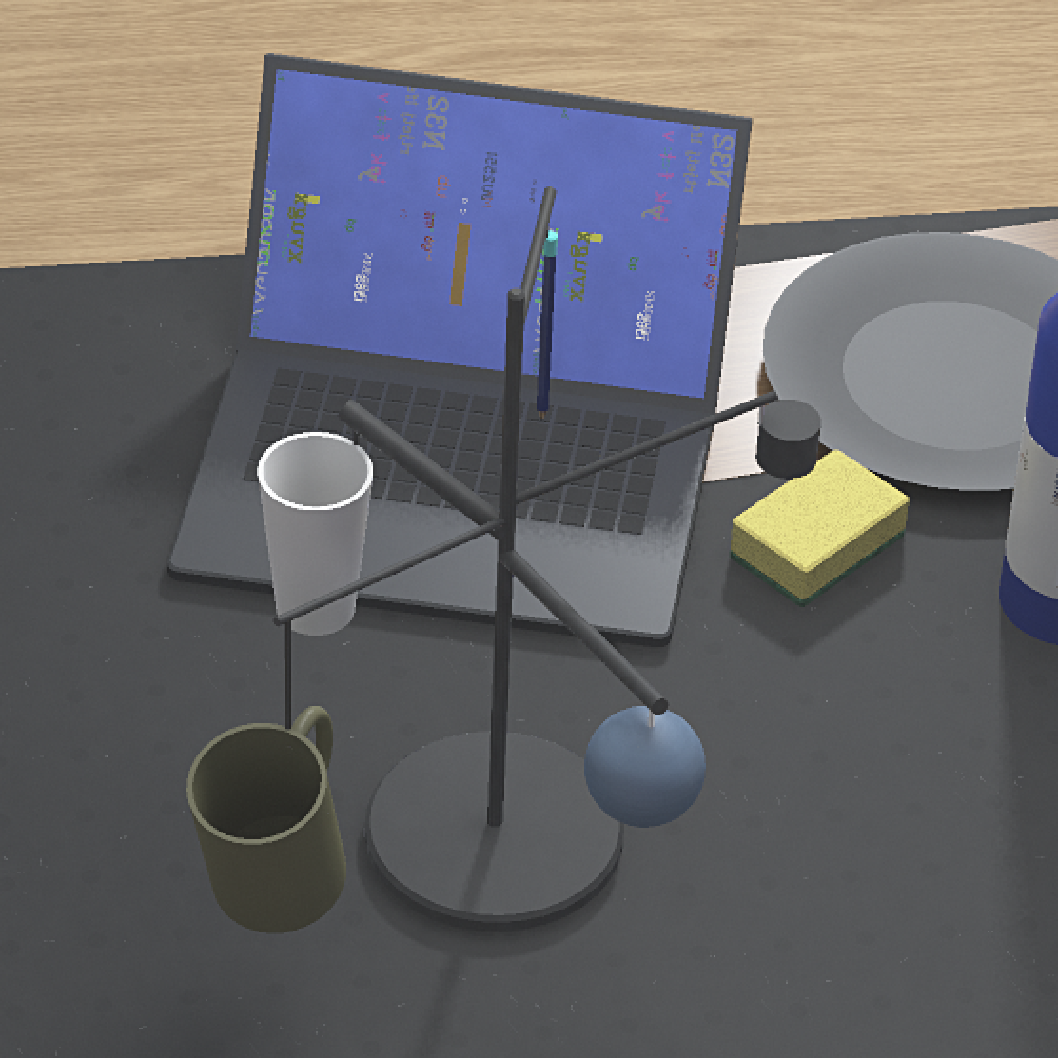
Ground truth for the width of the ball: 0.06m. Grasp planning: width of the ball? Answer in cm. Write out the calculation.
True size ~ 6.0 cm (as stated)
Answer: 6.0 cm
